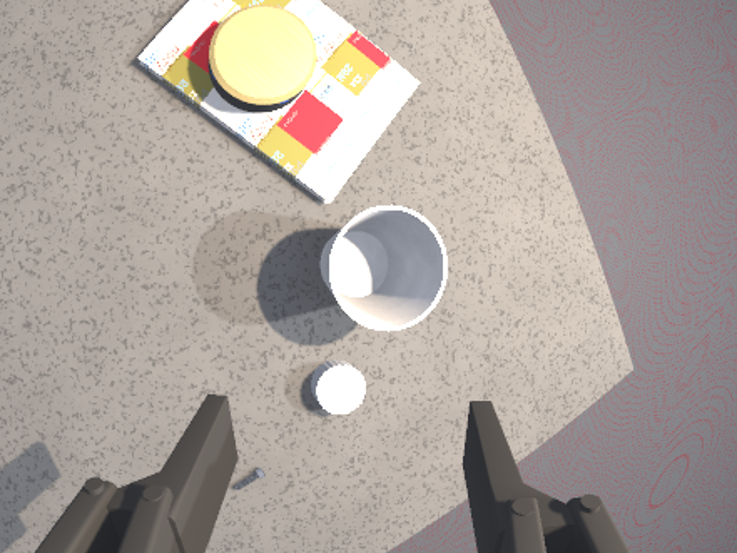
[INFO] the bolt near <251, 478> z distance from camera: 43 centimeters
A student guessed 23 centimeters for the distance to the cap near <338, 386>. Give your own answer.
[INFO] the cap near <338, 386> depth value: 44 centimeters
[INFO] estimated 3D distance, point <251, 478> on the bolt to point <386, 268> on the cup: 22 centimeters
